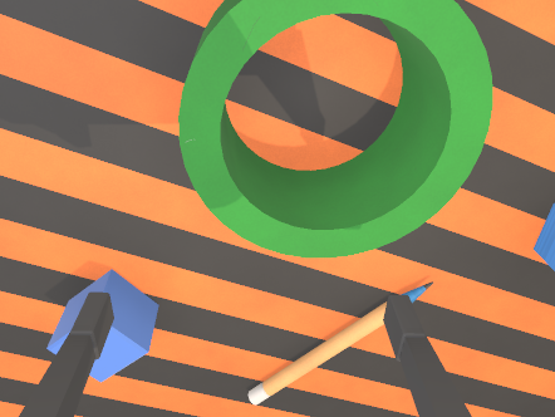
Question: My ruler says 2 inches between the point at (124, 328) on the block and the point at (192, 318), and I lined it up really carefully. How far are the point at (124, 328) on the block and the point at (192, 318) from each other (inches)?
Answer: 2 inches

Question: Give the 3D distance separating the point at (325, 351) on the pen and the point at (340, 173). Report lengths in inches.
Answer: 5 inches

